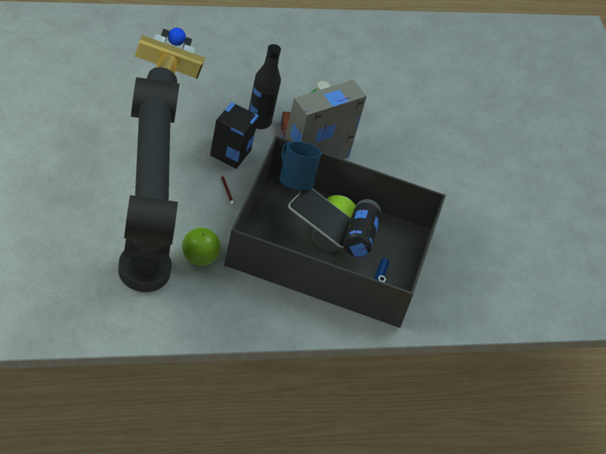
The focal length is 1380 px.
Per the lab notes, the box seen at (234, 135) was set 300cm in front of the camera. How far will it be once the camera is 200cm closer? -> 100cm
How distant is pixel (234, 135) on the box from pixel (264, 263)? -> 32cm
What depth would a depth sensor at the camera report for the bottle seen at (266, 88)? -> 306cm
